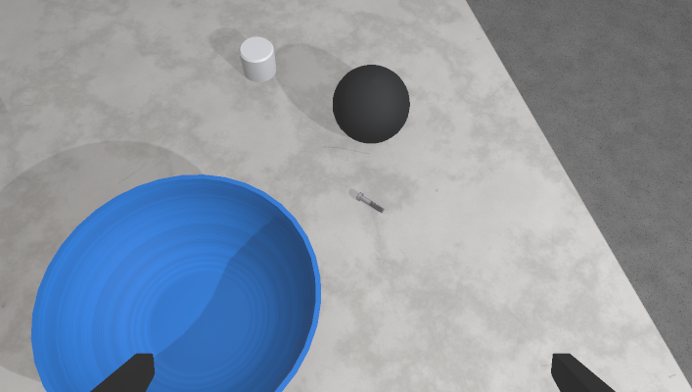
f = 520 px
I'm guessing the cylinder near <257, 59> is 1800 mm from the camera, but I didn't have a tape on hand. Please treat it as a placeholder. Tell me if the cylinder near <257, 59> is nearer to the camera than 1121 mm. yes
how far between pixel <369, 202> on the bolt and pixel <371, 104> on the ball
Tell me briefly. Looks like 69 mm.
